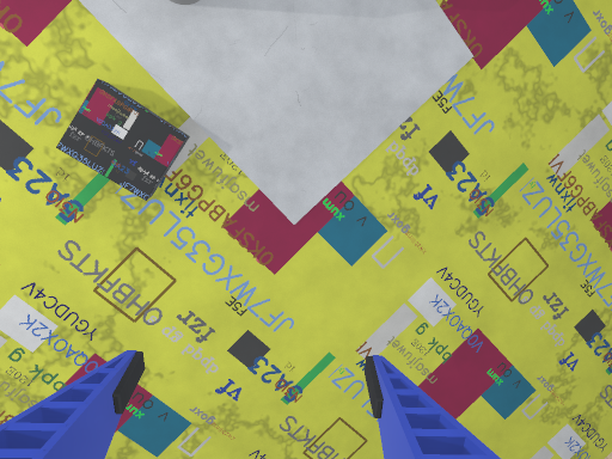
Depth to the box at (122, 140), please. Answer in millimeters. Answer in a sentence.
The distance from the camera to the box at (122, 140) is 333 mm.

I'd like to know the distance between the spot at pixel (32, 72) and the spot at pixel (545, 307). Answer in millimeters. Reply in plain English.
Straight-line distance, the spot at pixel (32, 72) to the spot at pixel (545, 307): 548 mm.

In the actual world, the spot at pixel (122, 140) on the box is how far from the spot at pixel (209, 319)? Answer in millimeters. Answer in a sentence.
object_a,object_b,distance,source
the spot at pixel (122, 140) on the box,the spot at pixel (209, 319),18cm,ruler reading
The Euclidean distance from the spot at pixel (122, 140) on the box to the spot at pixel (209, 319) measures 180 mm.

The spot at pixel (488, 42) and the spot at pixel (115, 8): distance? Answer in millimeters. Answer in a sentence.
Between the spot at pixel (488, 42) and the spot at pixel (115, 8), the distance is 324 mm.

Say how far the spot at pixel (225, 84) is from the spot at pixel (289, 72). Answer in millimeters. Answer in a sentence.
Taking depth into account, the spot at pixel (225, 84) and the spot at pixel (289, 72) are 56 mm apart.

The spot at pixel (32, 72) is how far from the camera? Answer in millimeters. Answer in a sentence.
The range from the camera to the spot at pixel (32, 72) is 335 mm.

